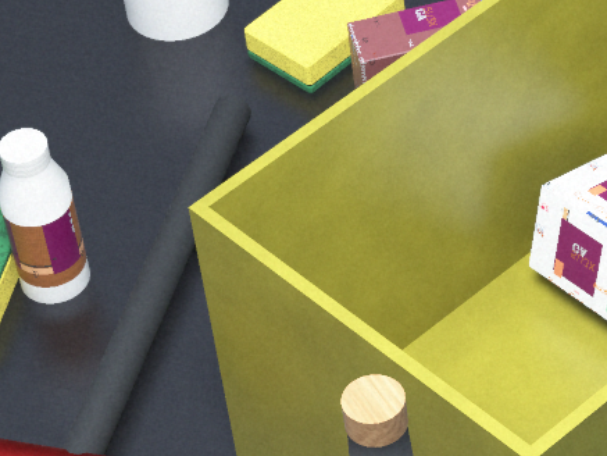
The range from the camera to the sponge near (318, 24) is 6.3ft.
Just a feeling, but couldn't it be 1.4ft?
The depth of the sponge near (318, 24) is 6.3ft.
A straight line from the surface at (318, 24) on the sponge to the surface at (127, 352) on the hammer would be 1ft long.
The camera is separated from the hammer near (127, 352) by 5.7ft.
